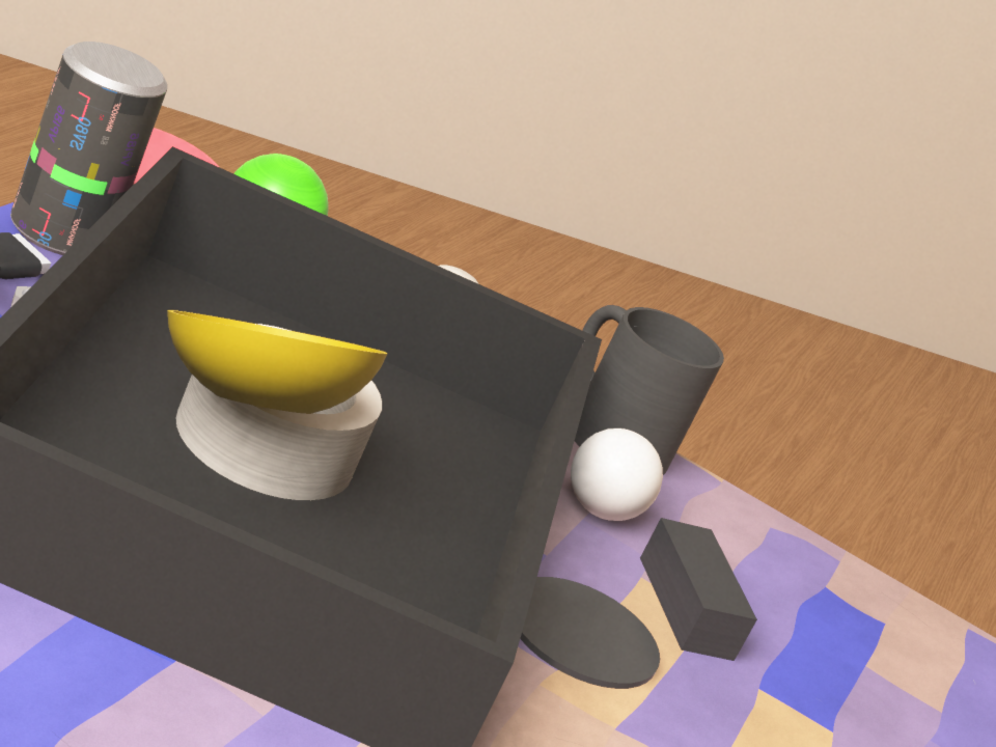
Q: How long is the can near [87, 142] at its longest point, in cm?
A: ~13.3 cm
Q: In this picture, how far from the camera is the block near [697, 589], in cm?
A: ~118.2 cm
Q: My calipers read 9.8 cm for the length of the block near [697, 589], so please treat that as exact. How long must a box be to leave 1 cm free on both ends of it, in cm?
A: 11.8 cm
